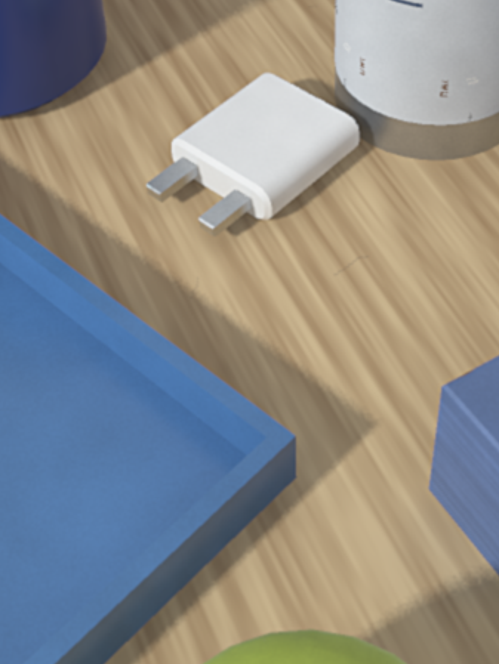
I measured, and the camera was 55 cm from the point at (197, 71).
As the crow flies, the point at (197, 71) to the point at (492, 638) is 29.2 cm.
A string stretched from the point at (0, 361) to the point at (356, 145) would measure 17.4 cm.
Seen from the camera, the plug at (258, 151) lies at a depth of 48.7 cm.
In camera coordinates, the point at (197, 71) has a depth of 55 cm.
